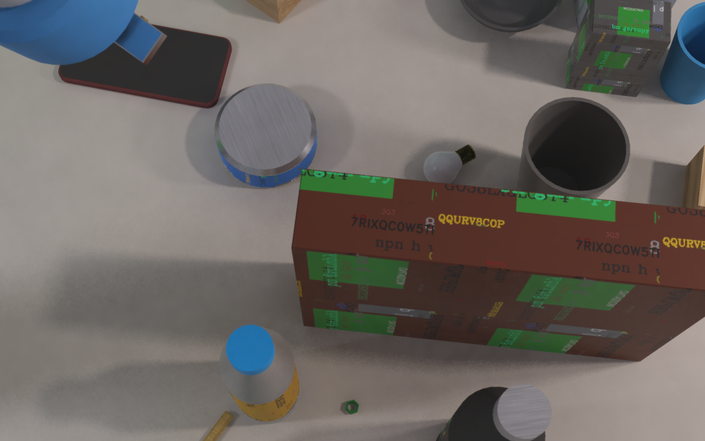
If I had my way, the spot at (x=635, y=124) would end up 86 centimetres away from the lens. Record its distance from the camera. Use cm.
84.5 centimetres
